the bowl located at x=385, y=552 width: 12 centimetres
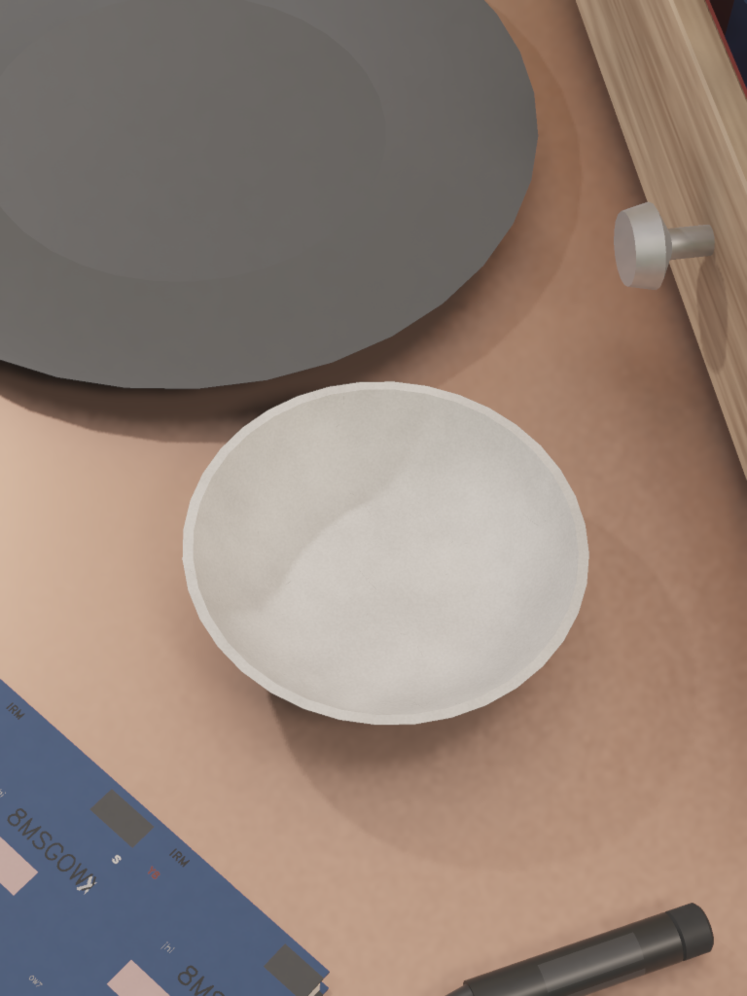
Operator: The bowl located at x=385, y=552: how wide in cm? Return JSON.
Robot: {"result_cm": 12}
